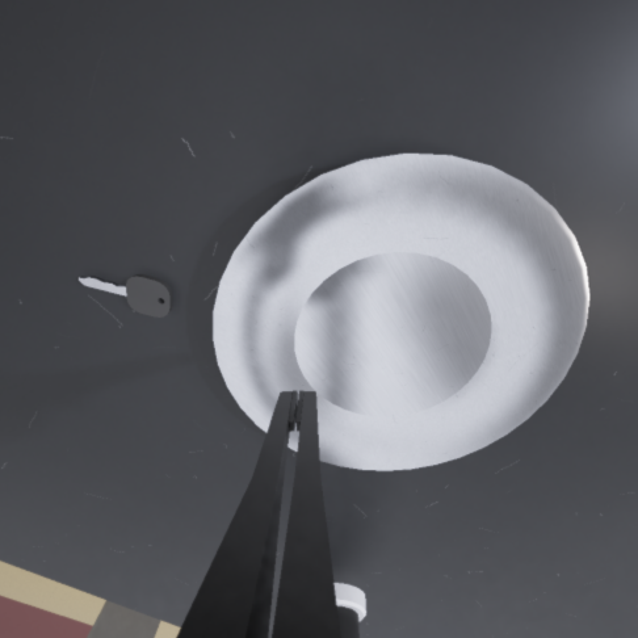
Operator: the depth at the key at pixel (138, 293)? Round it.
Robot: ~20 cm
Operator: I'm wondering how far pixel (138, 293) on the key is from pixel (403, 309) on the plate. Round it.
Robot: ~17 cm
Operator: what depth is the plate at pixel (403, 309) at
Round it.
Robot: ~19 cm
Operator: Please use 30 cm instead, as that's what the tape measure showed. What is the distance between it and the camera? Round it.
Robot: 30 cm
